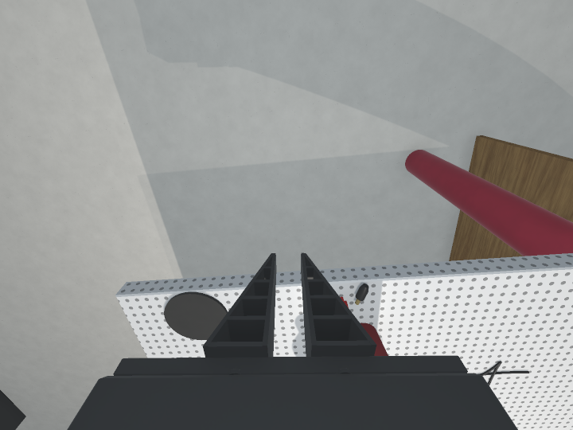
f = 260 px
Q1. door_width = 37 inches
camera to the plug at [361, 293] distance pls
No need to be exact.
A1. The plug at [361, 293] sits about 13 inches away.

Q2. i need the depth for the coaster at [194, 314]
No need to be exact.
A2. Depth: 14 inches.

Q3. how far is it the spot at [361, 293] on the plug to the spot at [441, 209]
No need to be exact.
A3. The distance is about 35 inches.

